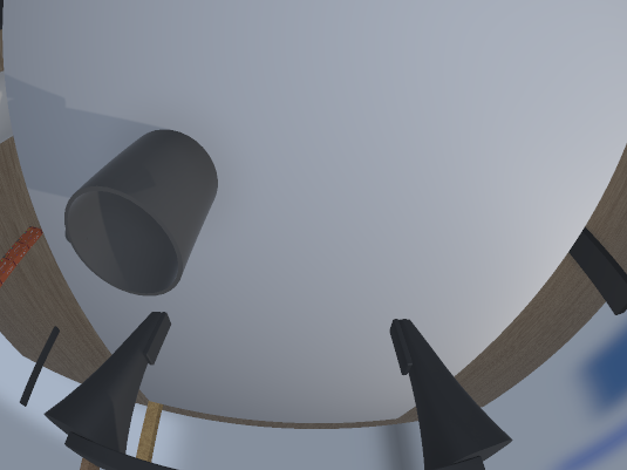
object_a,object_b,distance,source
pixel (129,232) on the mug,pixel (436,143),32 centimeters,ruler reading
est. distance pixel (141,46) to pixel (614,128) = 60 centimeters.
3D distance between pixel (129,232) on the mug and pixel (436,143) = 32 centimeters.
